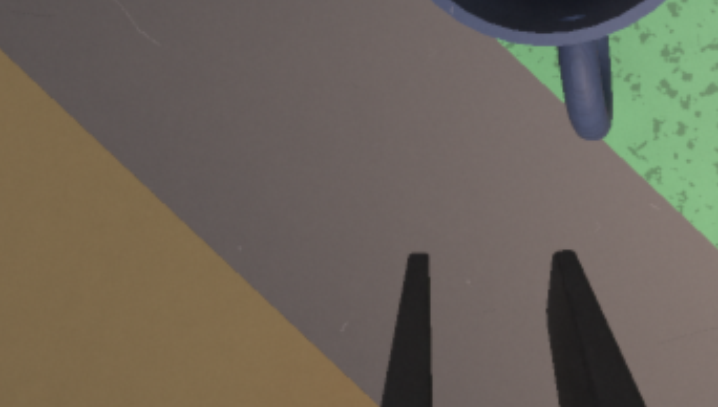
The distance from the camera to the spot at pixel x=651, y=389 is 32 centimetres.
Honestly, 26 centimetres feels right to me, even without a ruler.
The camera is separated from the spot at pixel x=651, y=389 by 32 centimetres.
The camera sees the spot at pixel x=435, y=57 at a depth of 30 centimetres.
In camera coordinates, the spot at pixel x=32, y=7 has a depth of 35 centimetres.
